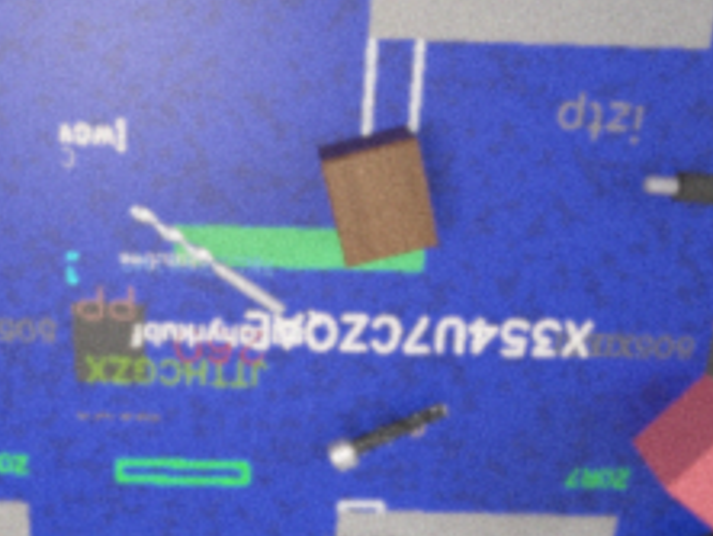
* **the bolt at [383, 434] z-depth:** 37.4 cm.
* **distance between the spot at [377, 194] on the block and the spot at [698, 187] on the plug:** 11 cm.
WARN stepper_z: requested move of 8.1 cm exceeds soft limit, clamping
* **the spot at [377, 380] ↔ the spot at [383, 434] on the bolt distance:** 2.1 cm.
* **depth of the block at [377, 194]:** 32.7 cm.
